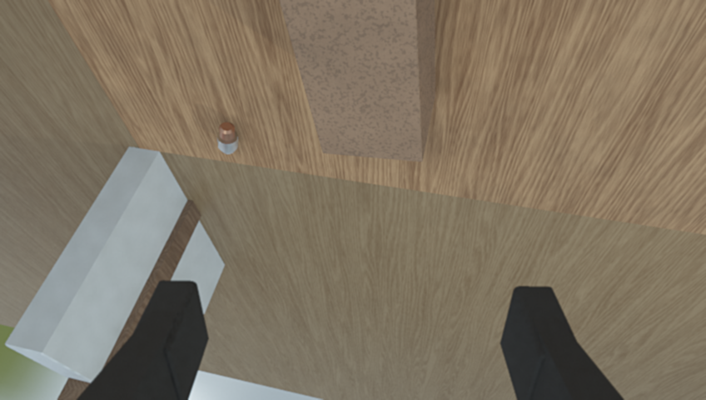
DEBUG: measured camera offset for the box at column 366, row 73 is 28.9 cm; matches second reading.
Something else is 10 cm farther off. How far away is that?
38.9 cm.

